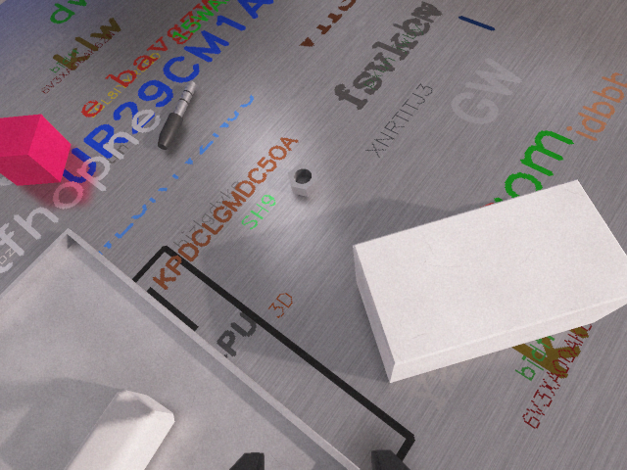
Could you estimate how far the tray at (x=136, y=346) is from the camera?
About 23.1 centimetres.
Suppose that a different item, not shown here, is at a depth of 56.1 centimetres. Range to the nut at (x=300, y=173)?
About 26.3 centimetres.
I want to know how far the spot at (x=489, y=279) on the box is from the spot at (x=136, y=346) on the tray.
About 17.5 centimetres.
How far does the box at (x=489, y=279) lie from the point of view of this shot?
About 17.7 centimetres.
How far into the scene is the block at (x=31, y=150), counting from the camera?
About 26.4 centimetres.
